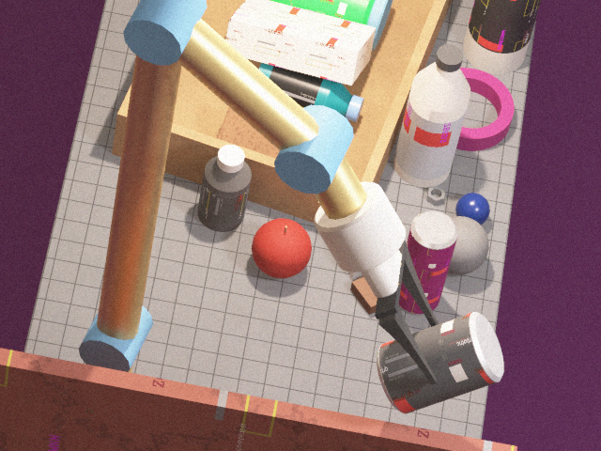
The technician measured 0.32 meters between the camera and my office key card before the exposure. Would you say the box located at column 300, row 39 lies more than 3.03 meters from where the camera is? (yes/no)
yes
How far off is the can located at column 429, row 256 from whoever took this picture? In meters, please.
3.83 meters
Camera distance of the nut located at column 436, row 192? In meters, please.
4.03 meters
